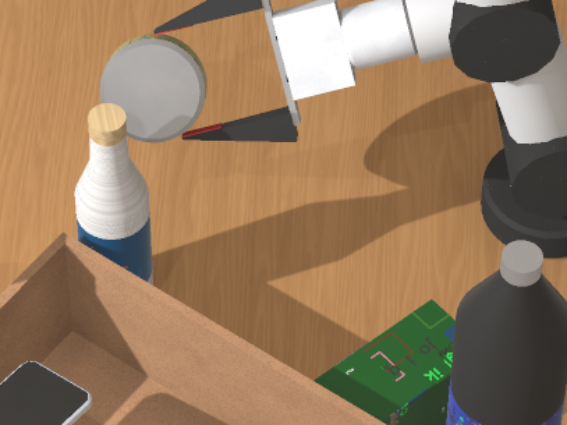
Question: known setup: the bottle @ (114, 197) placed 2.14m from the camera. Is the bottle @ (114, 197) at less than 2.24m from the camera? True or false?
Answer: true

